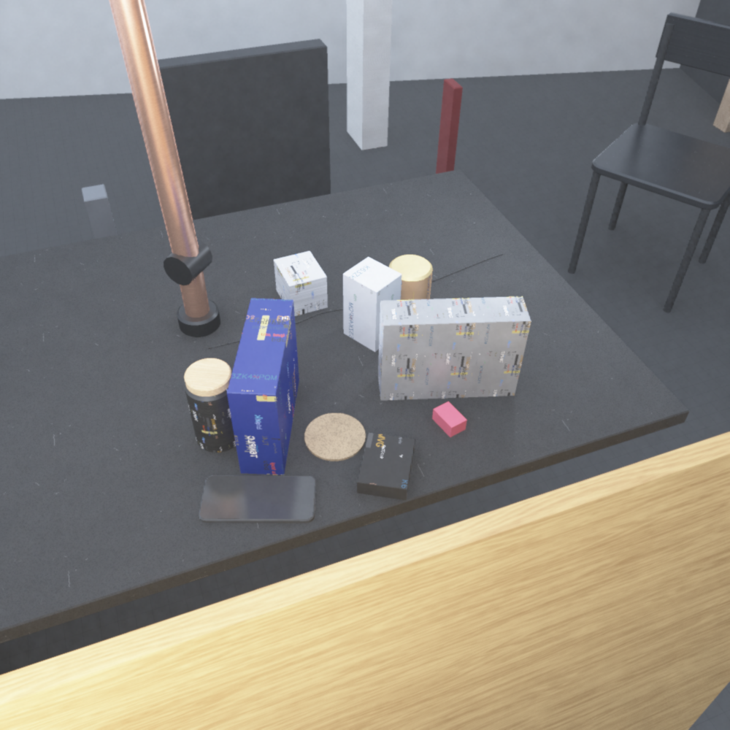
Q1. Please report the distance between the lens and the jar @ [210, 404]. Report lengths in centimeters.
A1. 100.6 centimeters

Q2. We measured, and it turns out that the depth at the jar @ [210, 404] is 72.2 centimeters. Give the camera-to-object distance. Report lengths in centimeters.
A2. 72.2 centimeters

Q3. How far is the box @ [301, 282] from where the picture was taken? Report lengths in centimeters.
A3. 91.1 centimeters

